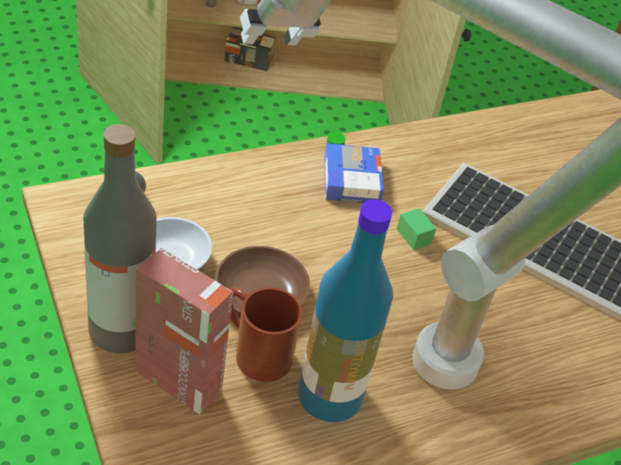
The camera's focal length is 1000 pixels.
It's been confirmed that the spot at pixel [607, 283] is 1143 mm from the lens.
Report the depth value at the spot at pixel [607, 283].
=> 1143 mm
